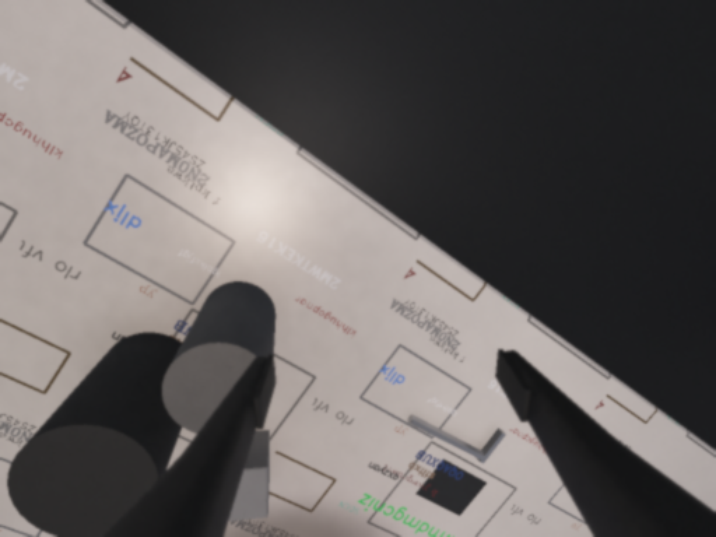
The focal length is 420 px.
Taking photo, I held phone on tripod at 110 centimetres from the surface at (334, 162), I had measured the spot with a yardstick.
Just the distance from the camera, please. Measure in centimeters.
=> 110 cm
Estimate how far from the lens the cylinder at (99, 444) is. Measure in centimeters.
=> approx. 16.6 cm
